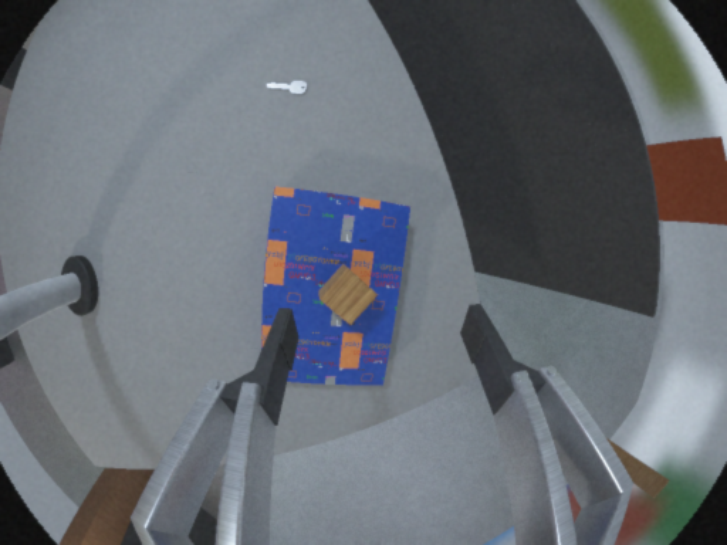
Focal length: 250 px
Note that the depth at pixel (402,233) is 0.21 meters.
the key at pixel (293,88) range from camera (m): 0.194
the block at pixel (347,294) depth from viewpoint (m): 0.177
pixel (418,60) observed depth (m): 0.496
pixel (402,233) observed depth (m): 0.21
